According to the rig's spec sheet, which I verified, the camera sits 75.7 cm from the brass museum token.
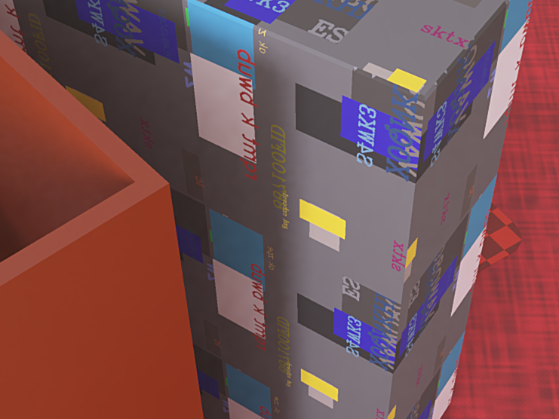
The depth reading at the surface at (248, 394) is 39 cm.
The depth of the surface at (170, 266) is 23.6 cm.
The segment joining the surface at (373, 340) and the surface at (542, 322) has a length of 17.1 cm.
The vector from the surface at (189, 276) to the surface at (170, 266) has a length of 12 cm.
